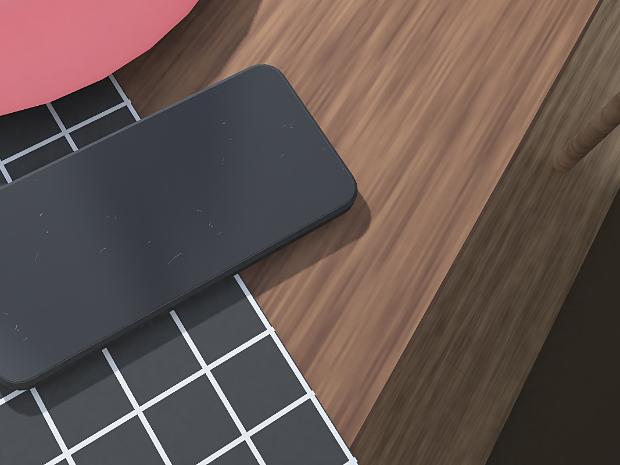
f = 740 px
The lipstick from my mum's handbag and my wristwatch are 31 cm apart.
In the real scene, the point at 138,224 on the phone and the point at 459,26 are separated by 16.7 cm, point to point.
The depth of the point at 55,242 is 26.8 cm.
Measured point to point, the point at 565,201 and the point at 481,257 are 14.9 cm apart.
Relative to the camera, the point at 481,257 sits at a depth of 97.6 cm.
